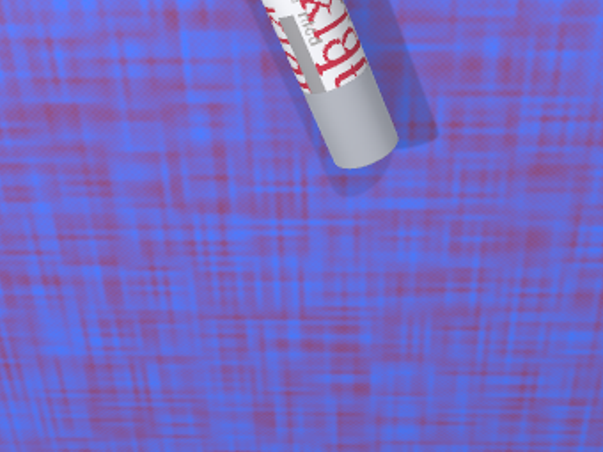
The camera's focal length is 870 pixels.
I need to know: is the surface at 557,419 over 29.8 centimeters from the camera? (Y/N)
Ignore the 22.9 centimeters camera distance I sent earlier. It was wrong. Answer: N
